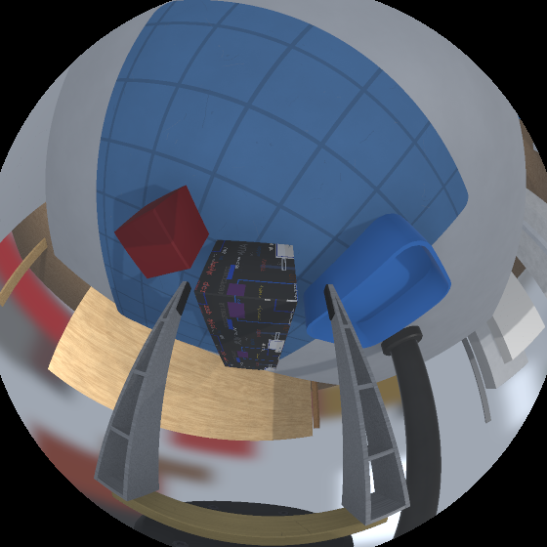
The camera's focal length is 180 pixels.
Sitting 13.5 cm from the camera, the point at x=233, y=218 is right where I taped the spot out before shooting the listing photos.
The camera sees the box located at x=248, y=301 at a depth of 10.8 cm.
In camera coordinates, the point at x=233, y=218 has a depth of 13.5 cm.
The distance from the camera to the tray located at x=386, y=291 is 18.5 cm.
